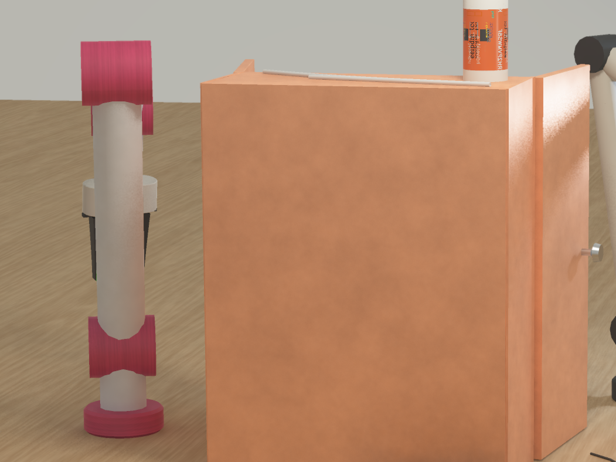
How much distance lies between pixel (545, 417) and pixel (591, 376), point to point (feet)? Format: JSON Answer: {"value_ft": 1.7}
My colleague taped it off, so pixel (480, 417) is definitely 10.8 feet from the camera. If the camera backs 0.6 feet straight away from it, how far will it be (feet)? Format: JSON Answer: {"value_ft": 11.4}
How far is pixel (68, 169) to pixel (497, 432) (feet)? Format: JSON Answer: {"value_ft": 12.1}
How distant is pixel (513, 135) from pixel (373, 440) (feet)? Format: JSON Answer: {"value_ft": 1.6}
